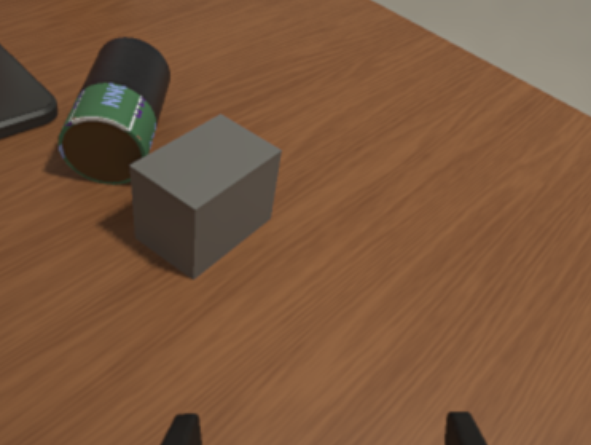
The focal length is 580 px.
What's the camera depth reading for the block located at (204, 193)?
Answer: 19.4 cm
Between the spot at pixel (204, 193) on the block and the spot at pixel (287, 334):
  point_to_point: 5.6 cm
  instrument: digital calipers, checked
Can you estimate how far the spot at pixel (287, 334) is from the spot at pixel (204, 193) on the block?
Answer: 5.6 cm
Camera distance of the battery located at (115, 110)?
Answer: 22.4 cm
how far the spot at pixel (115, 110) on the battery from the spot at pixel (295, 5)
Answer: 20.1 cm
